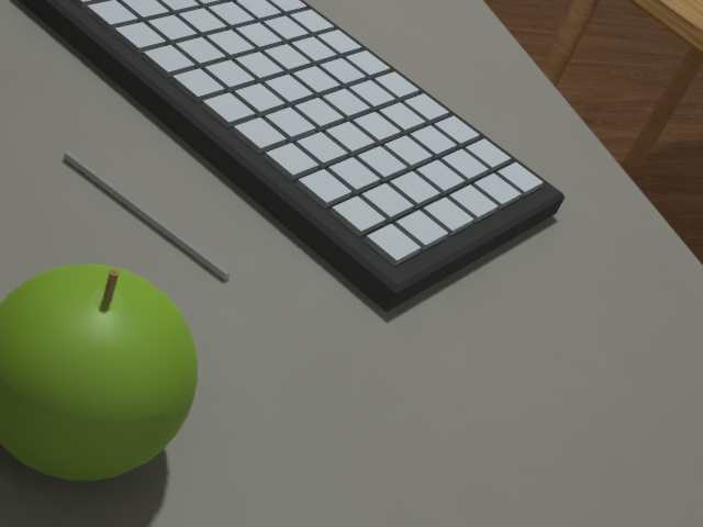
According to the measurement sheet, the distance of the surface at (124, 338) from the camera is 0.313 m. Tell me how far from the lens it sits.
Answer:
0.313 m
